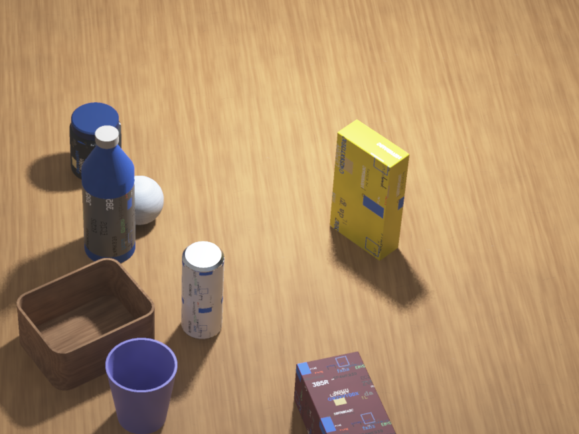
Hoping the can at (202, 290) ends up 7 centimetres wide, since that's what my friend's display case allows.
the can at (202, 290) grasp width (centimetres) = 5
